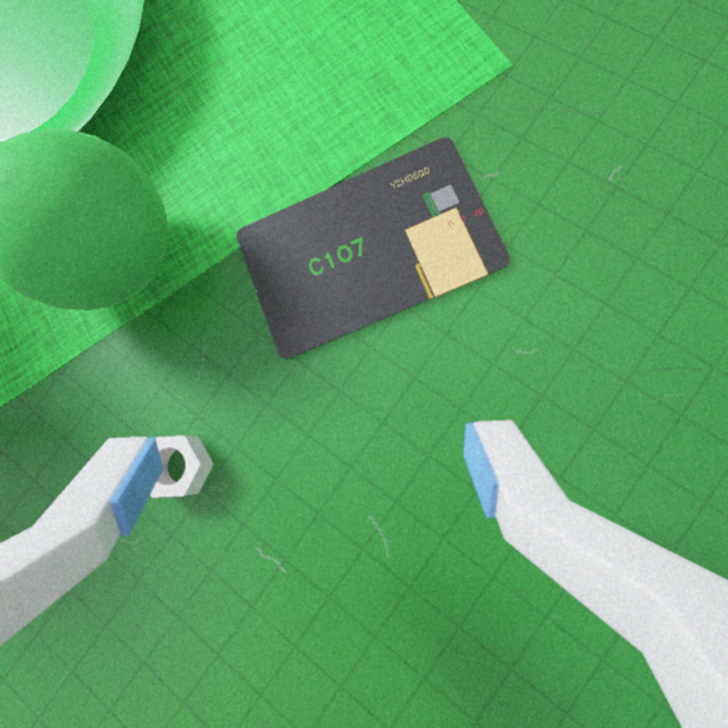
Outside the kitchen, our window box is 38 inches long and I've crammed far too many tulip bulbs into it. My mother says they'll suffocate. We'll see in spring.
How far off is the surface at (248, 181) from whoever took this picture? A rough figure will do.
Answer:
8 inches
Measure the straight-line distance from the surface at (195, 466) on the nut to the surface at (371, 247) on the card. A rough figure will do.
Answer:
4 inches
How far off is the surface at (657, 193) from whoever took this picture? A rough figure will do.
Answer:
7 inches
